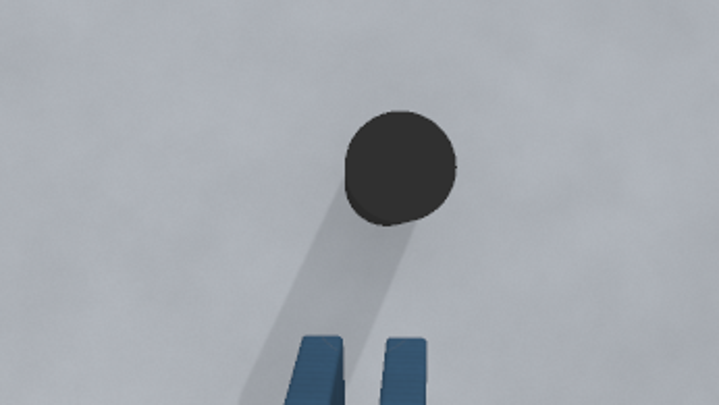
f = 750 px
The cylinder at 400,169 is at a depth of 193 mm.
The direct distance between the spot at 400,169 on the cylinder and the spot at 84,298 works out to 121 mm.
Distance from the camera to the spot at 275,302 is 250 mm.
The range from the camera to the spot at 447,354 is 250 mm.
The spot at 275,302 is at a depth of 250 mm.
